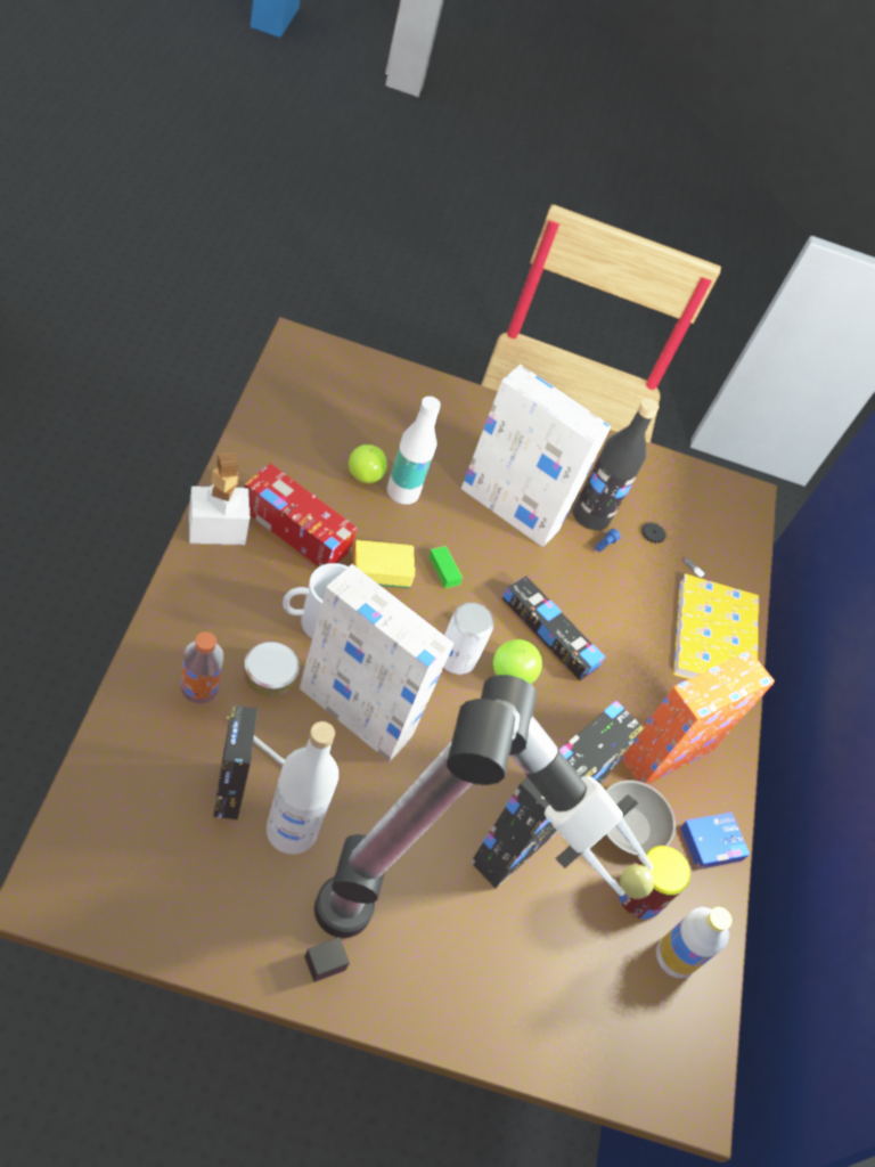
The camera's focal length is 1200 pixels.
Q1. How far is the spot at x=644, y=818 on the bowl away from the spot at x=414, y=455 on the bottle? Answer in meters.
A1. 0.72m.

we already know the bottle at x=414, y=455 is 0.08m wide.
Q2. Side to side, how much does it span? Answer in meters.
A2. 0.08m.

